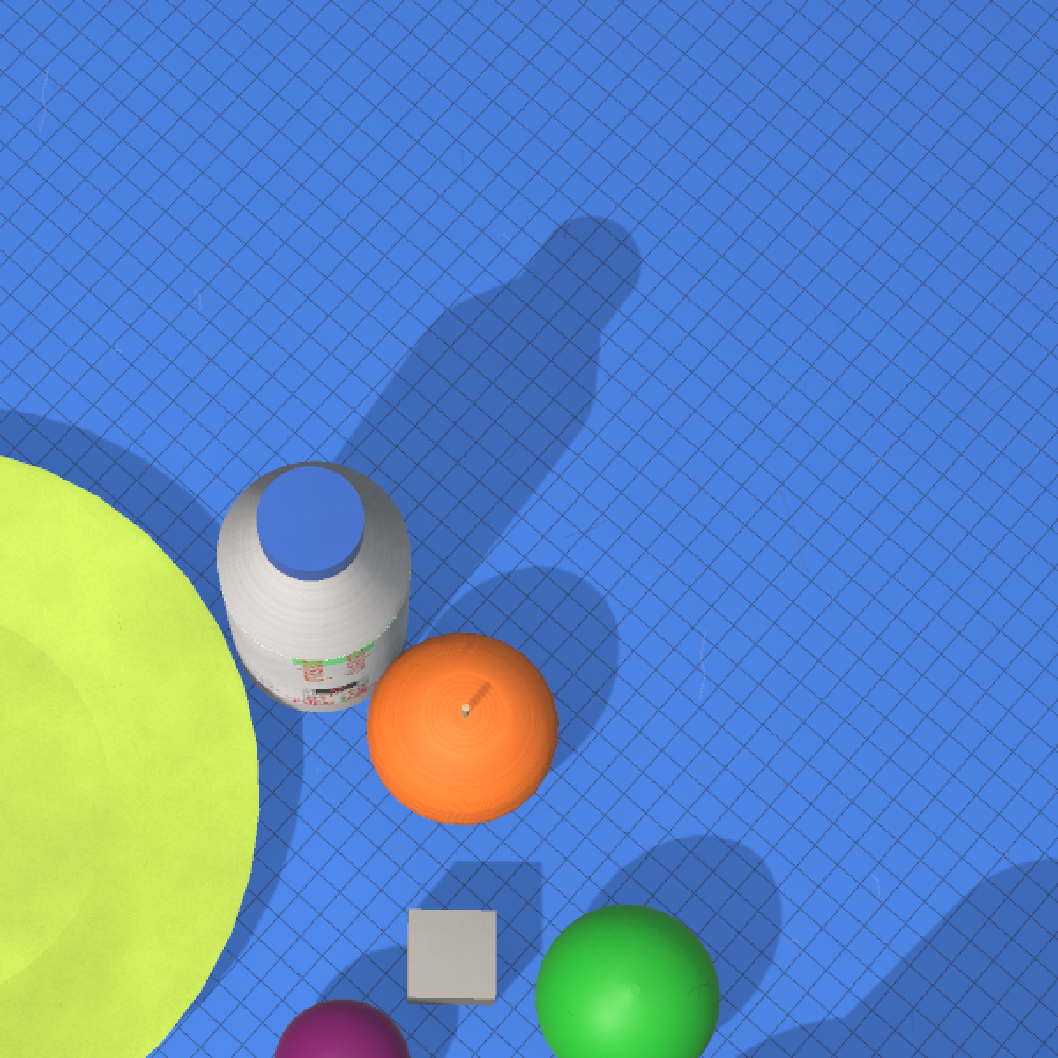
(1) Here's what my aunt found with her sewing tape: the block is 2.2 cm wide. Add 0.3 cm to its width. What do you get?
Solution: That comes to 2.5 cm.
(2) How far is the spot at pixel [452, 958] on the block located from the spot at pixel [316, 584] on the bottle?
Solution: The vector from the spot at pixel [452, 958] on the block to the spot at pixel [316, 584] on the bottle has a length of 12.1 cm.
